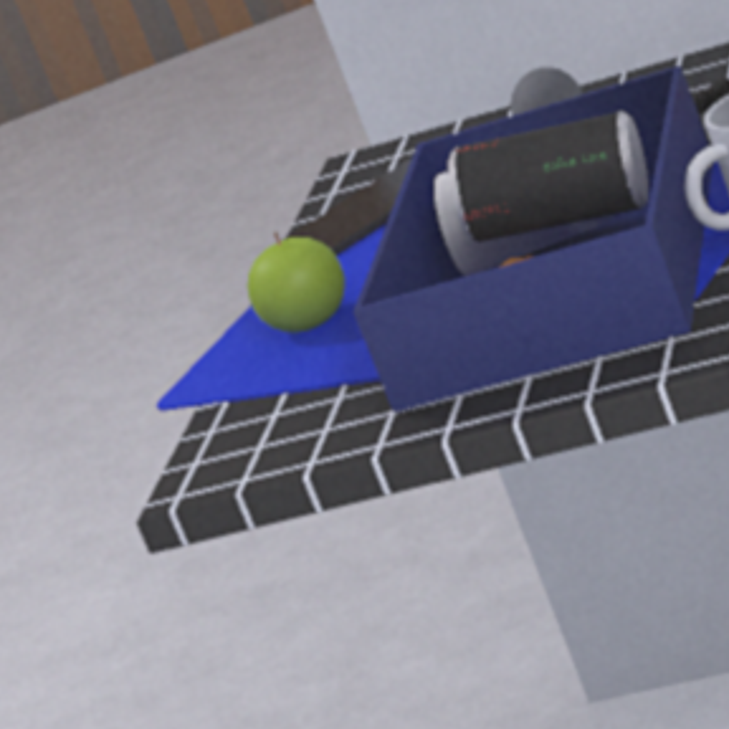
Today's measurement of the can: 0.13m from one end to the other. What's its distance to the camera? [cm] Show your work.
True size ~ 13.0 cm (as stated)
Edges: (453, 198), (641, 158)
Apparent size = sqrt((641 - 453)**2 + (198 - 158)**2) = 192 px
Focal length ~ 3050 px
Distance = focal length * true size / apparent size = 3050 * 13.0 / 192 = 206.5 cm
